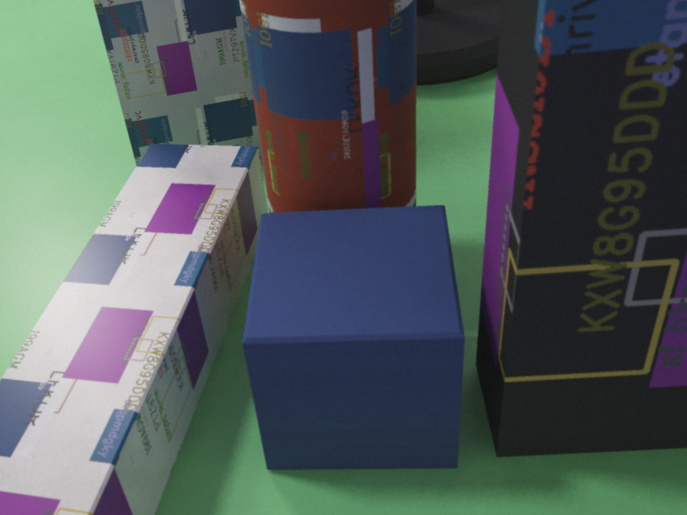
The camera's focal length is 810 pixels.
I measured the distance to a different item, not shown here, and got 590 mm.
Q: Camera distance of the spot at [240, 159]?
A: 319 mm
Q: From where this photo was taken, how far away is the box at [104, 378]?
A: 231 mm
